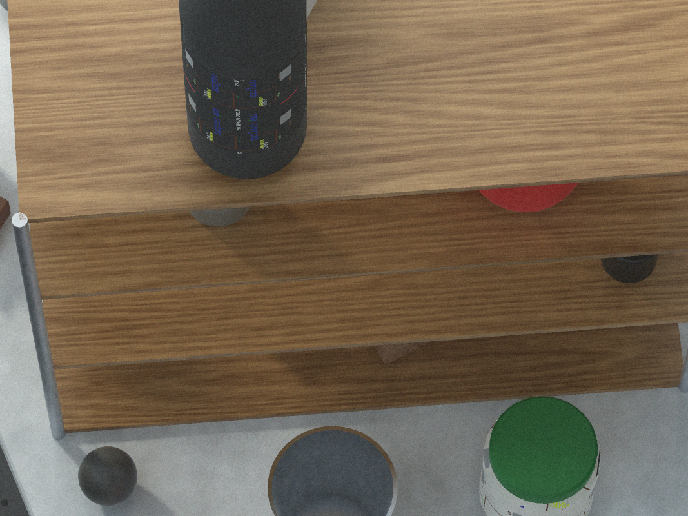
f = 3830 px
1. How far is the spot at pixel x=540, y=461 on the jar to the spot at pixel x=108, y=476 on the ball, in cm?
Approx. 31 cm
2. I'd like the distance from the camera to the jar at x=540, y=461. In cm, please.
Approx. 267 cm
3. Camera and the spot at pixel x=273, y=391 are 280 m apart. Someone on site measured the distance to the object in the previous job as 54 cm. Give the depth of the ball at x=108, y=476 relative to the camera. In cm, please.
Approx. 273 cm
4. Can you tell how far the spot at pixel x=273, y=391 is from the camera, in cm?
I think there's been a mix-up: it looks like 279 cm, not 280 m.
